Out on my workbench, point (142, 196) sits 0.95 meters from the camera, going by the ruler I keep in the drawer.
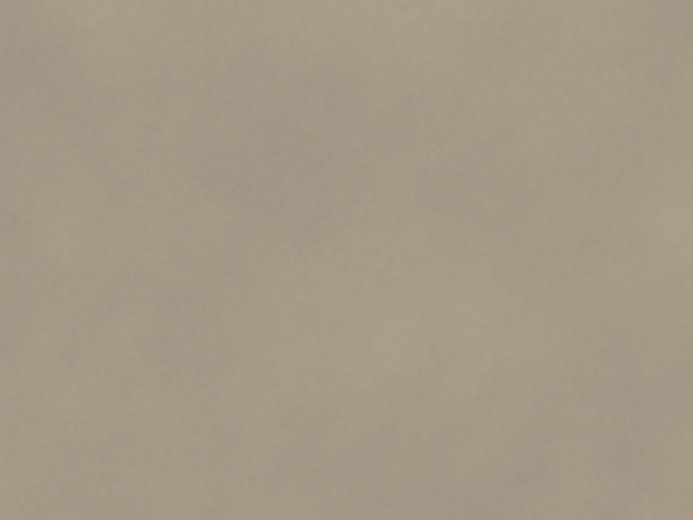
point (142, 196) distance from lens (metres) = 0.95
